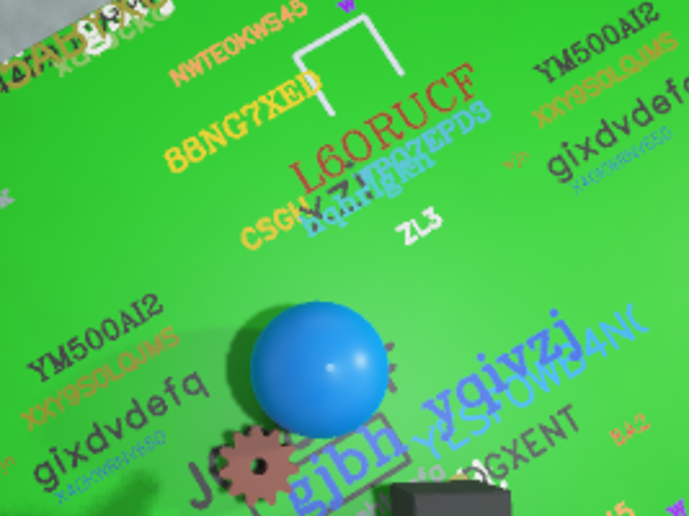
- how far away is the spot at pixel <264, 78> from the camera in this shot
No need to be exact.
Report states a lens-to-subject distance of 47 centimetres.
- 47 centimetres
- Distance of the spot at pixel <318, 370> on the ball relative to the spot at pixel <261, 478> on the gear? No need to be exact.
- about 8 centimetres
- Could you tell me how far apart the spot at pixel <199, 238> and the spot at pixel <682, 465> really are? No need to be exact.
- about 31 centimetres
